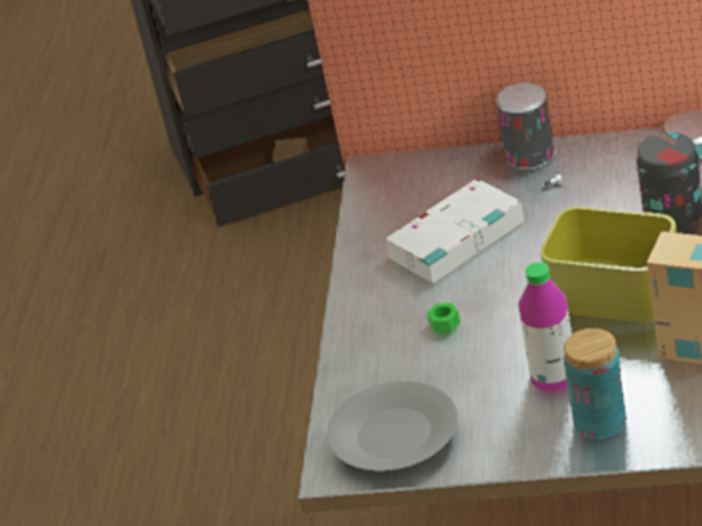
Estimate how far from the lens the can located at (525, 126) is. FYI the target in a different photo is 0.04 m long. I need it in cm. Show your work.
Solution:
Actual span: about 12.5 cm
Endpoints: (518, 83), (532, 167)
Apparent span = sqrt((532 - 518)^2 + (167 - 83)^2) = 85 px
Focal length: about 2230 px
Distance from the camera = focal length * actual span / apparent span = 2230 * 12.5 / 85 = 327.9 cm
